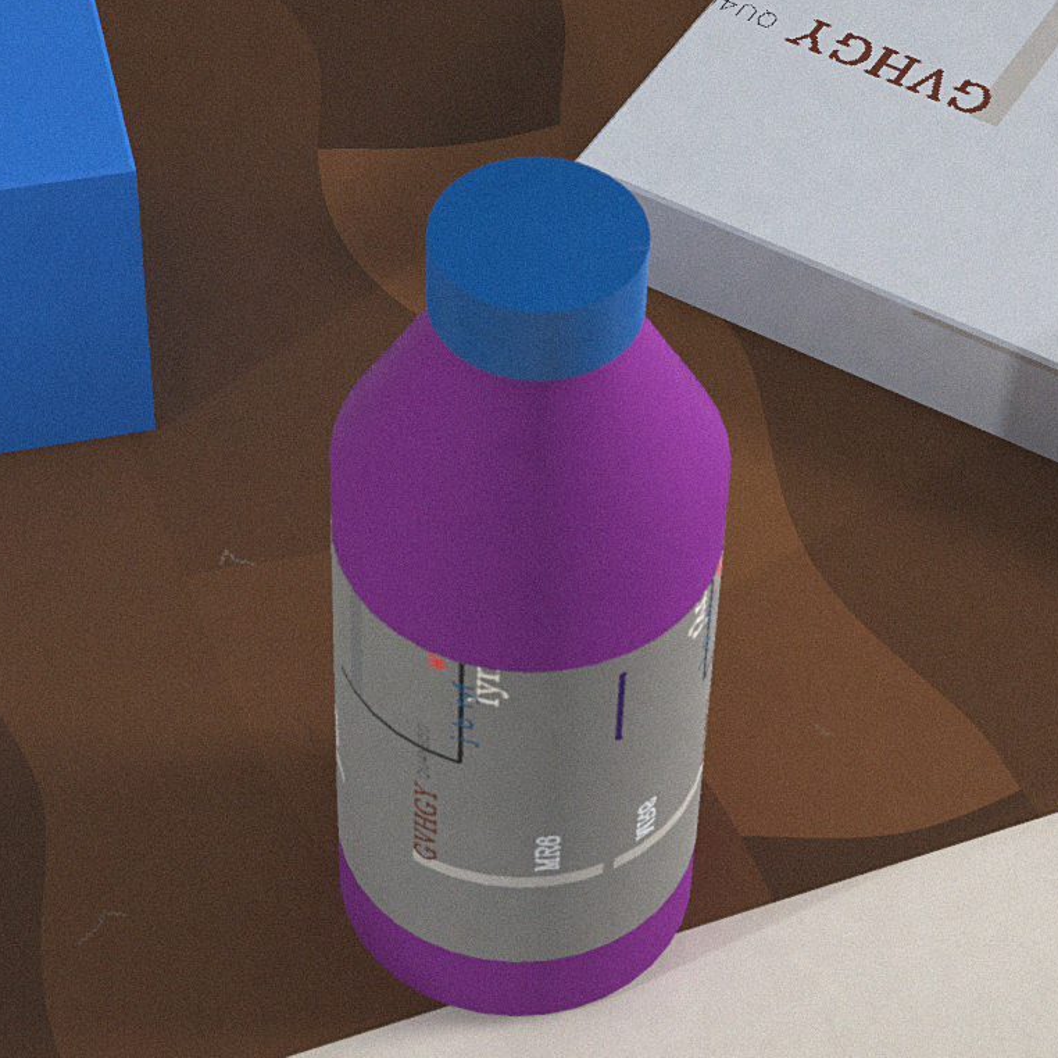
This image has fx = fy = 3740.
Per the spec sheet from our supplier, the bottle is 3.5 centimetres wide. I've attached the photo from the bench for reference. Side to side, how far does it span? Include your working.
Real size ≈ 3.5 cm (given)
So the width is 3.5 cm.
